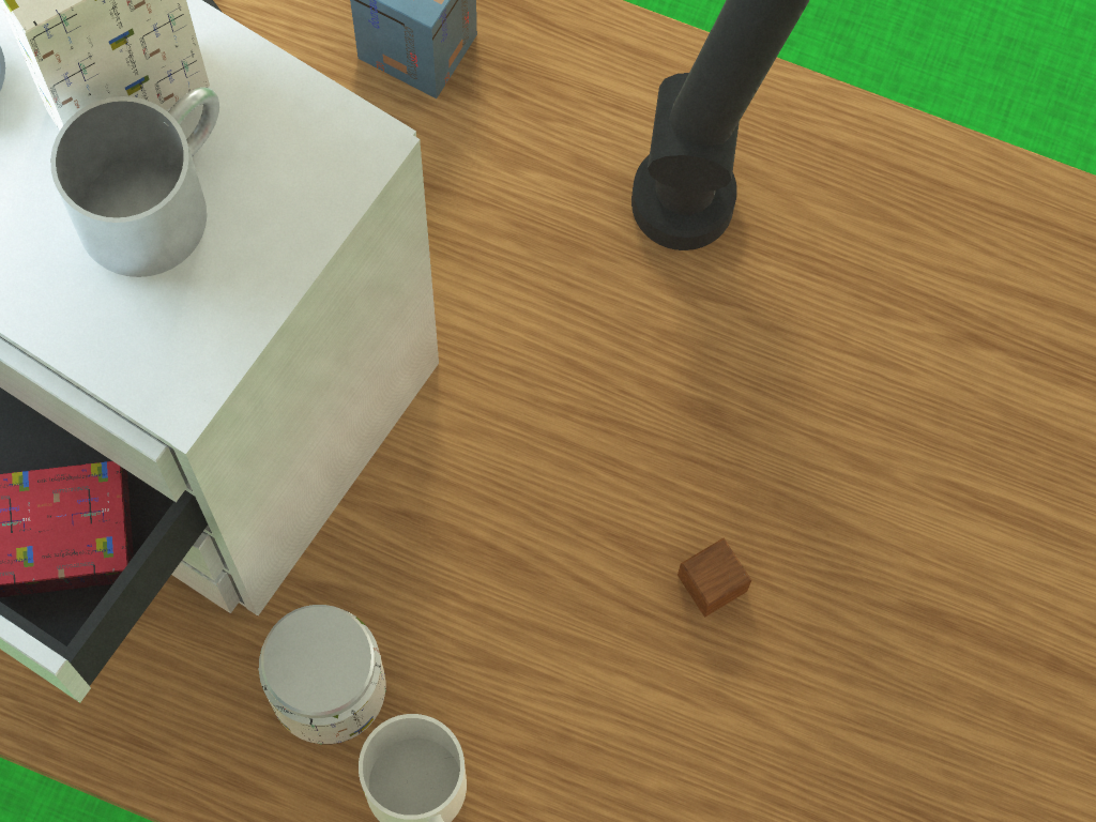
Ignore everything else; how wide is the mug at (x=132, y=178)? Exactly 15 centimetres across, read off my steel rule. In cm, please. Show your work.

Actual size ≈ 15.0 cm (given)
No estimate is needed, so the answer is 15.0 cm.
